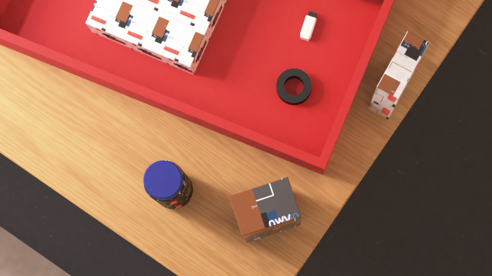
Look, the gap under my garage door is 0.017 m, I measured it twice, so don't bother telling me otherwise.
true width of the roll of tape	0.06 m
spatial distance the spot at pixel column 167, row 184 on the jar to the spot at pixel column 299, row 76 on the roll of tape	0.3 m
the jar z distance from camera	1.53 m
